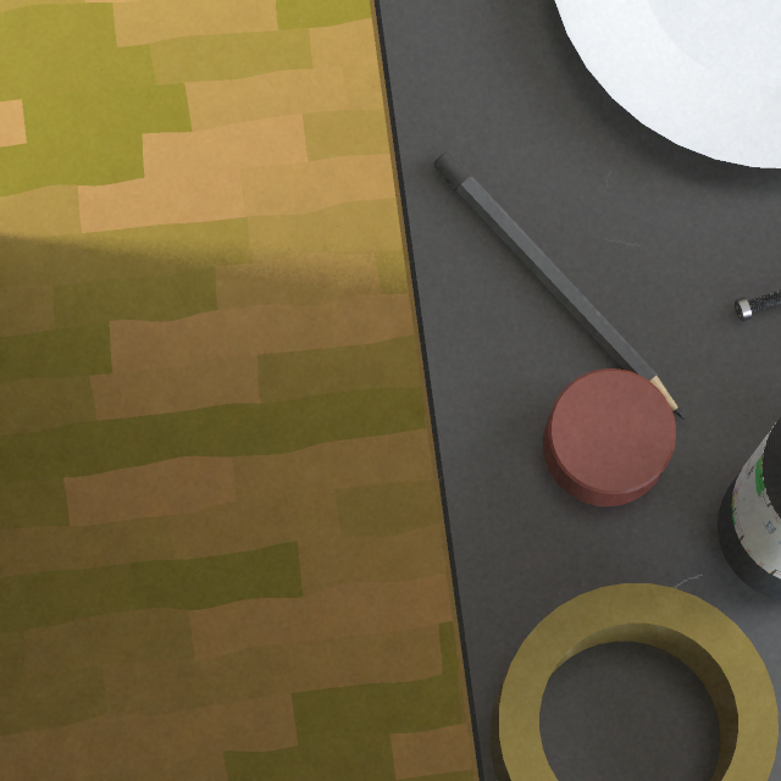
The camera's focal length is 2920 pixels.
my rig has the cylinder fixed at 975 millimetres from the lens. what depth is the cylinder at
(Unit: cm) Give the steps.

Depth ≈ 97.5 cm (from the question)
There's nothing to calculate: the depth is 97.5 cm.
